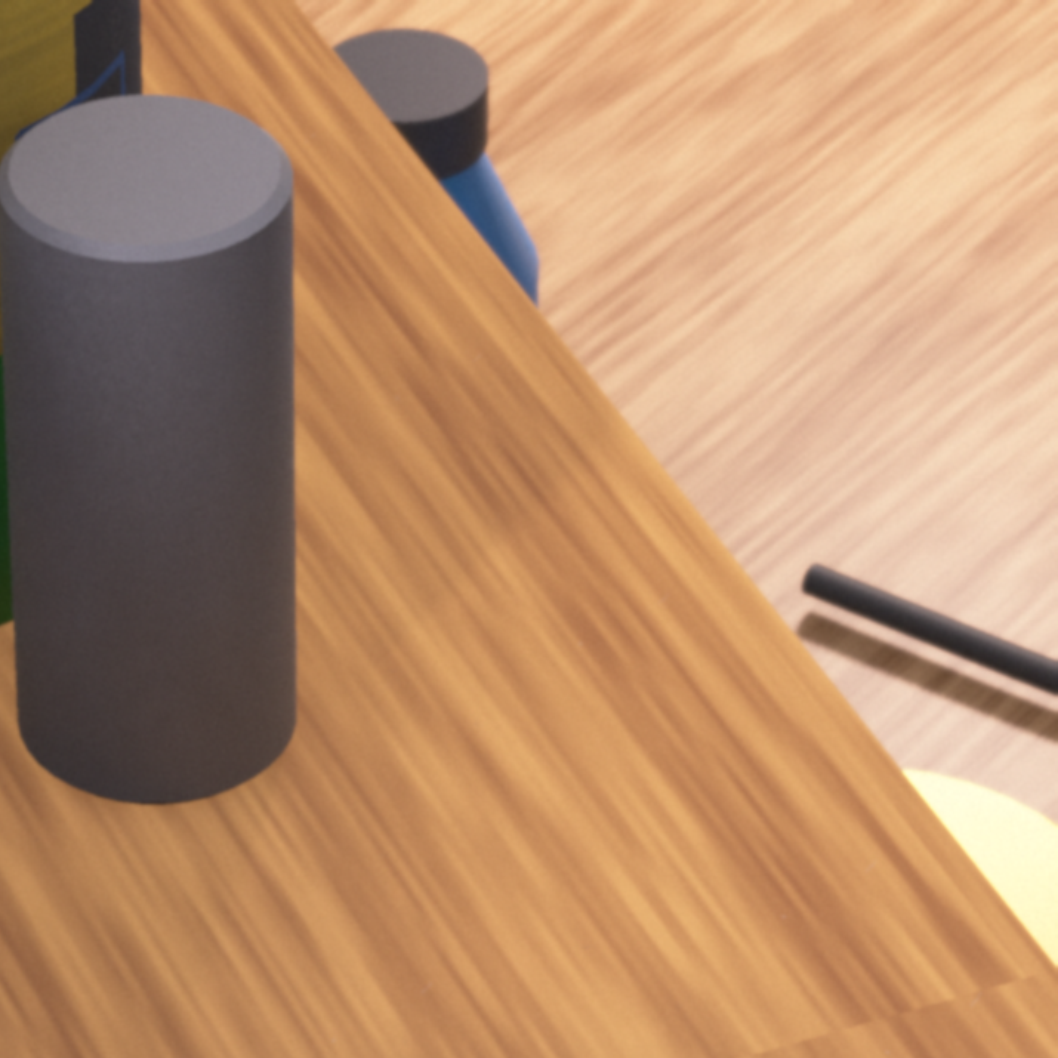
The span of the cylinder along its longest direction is 85 millimeters.
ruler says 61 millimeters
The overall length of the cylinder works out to 61 millimeters.
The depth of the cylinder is 536 millimeters.
